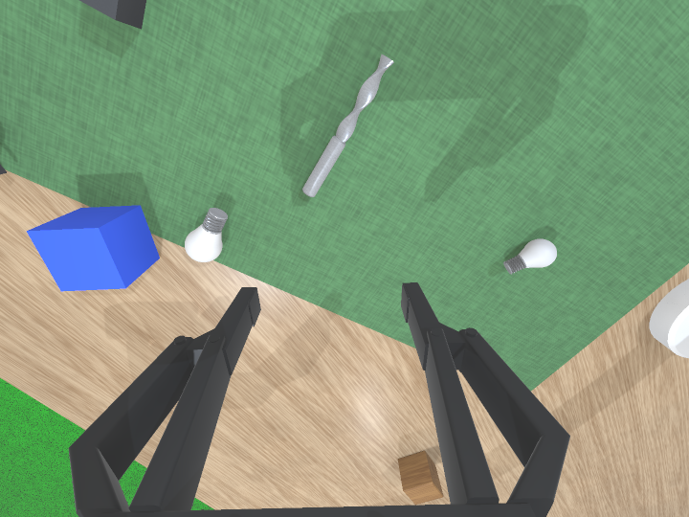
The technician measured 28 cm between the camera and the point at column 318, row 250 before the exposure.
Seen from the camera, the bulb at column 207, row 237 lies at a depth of 24.6 cm.
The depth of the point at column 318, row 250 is 28 cm.
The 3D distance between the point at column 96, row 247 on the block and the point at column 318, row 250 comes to 16.7 cm.
